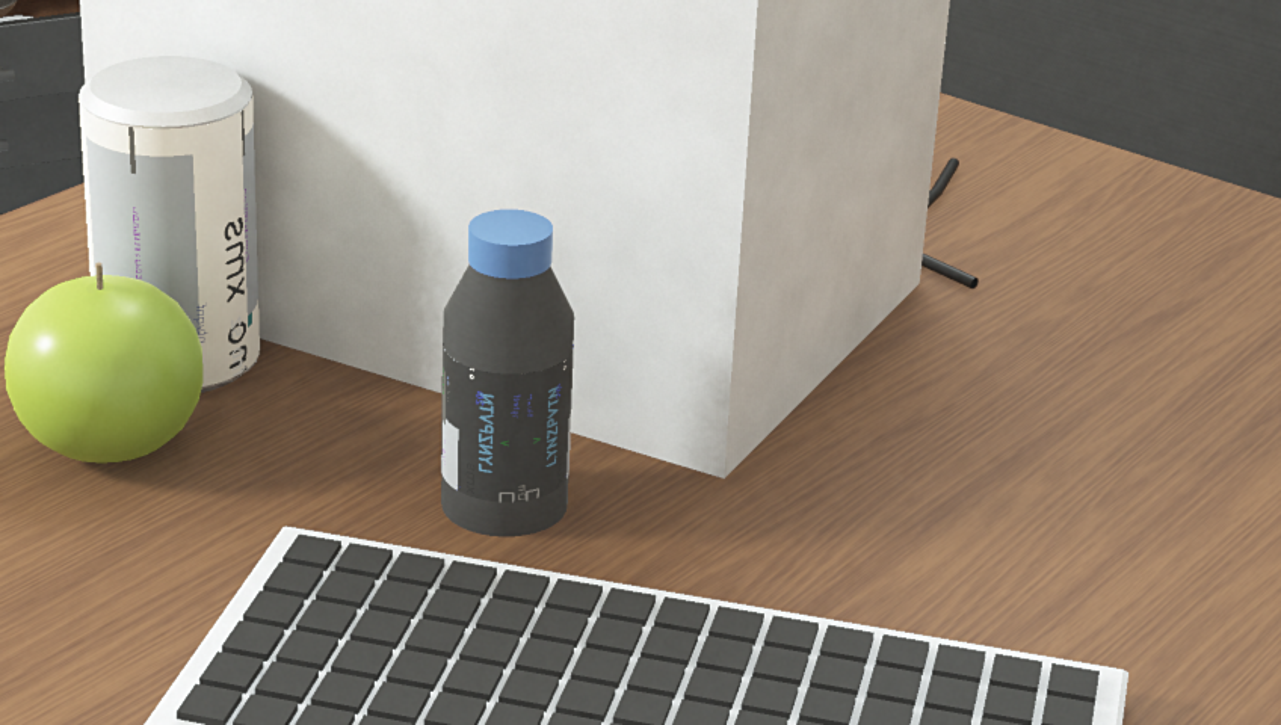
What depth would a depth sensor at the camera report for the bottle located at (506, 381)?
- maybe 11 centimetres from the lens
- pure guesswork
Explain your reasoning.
Real span ~ 4.6 cm
Endpoints: (444, 371), (572, 373)
Span in pixels = sqrt((572 - 444)**2 + (373 - 371)**2) = 128 px
Focal length ~ 2560 px
Distance from the camera = focal length * real span / span in pixels = 2560 * 4.6 / 128 = 92.0 cm
